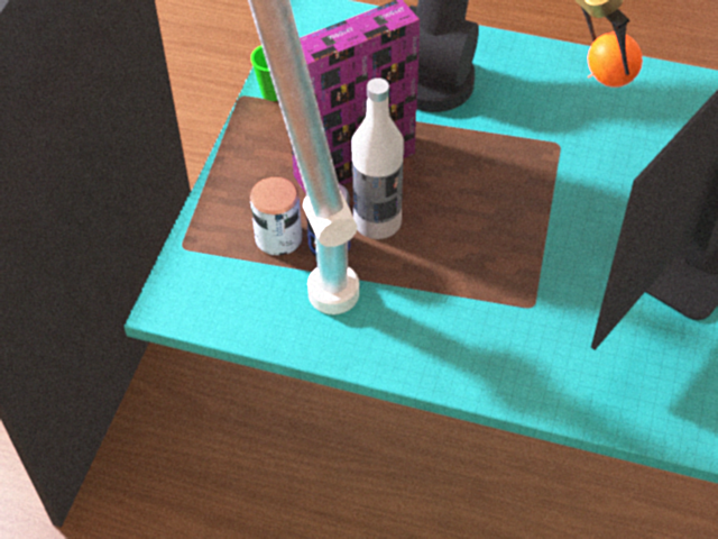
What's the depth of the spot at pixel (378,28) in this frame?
1.8 m.
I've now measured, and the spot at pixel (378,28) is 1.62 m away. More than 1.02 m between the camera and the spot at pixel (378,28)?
Yes.
